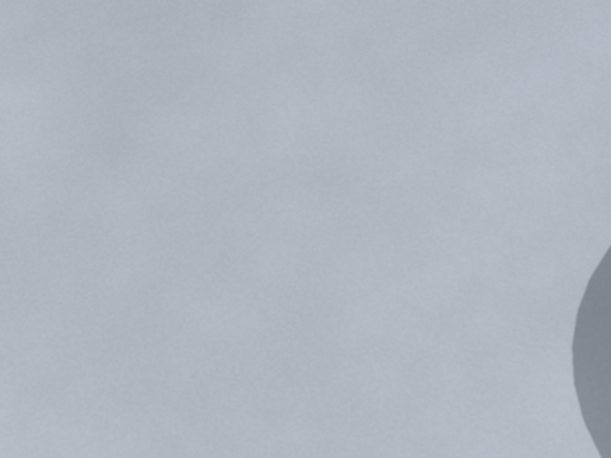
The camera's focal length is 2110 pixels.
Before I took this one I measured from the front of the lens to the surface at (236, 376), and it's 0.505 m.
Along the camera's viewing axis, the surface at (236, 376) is 0.505 m out.
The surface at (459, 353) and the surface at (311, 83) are 0.091 m apart.
